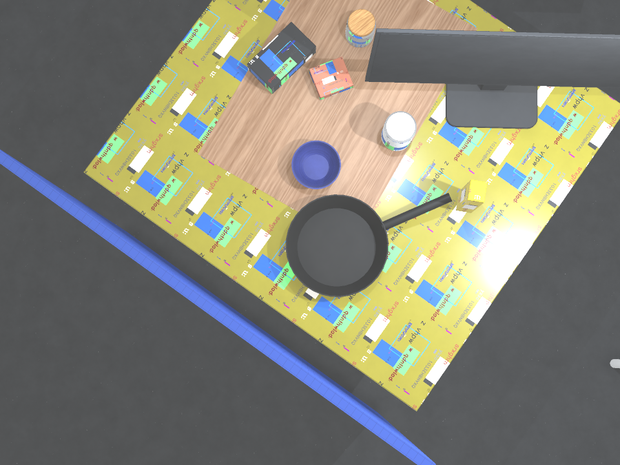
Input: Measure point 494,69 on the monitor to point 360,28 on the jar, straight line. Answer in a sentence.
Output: Taking depth into account, point 494,69 on the monitor and point 360,28 on the jar are 1.1 ft apart.
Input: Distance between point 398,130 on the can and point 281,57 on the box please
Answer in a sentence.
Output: Taking depth into account, point 398,130 on the can and point 281,57 on the box are 1.1 ft apart.
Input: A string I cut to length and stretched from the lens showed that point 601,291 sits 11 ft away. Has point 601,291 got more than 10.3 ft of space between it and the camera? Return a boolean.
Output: true
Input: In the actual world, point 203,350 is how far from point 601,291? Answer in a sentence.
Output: The distance from point 203,350 to point 601,291 is 4.2 ft.
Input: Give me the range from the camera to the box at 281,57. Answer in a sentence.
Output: In camera coordinates, the box at 281,57 has a depth of 8.1 ft.
